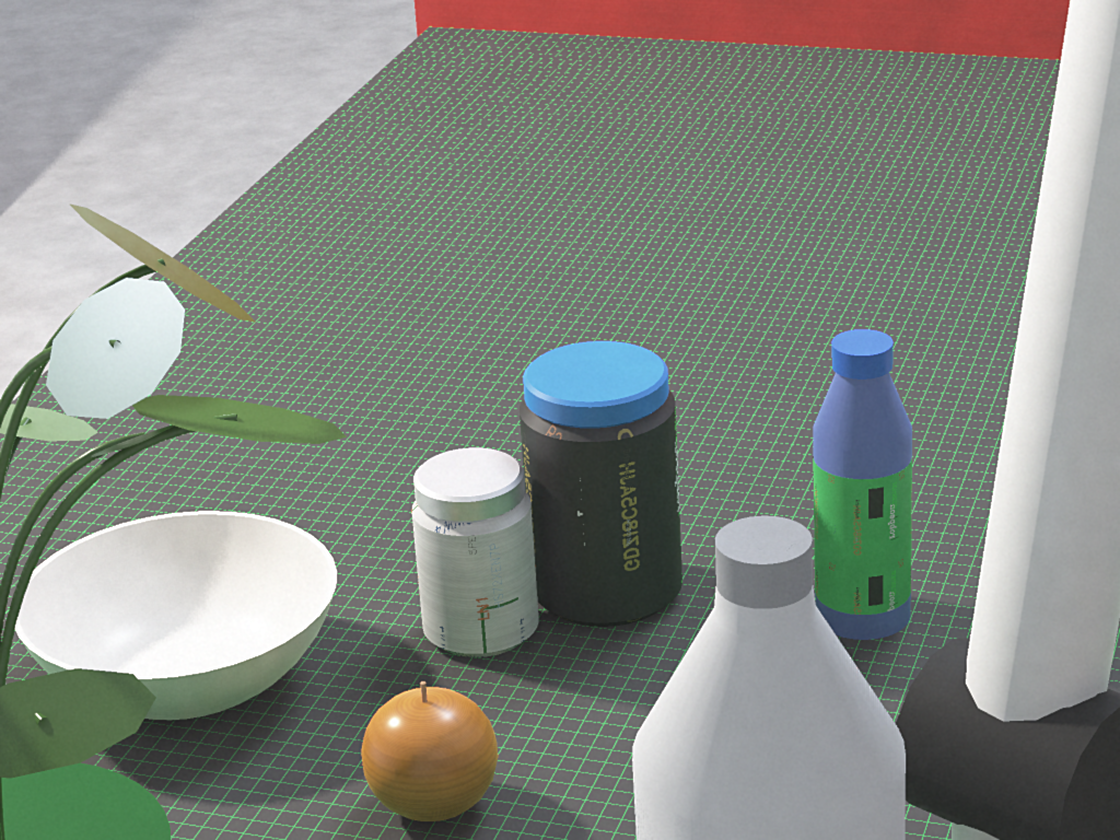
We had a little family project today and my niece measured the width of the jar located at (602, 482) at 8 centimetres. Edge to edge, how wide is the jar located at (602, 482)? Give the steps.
Real size ~ 8.0 cm (from the question)
Answer: 8.0 cm
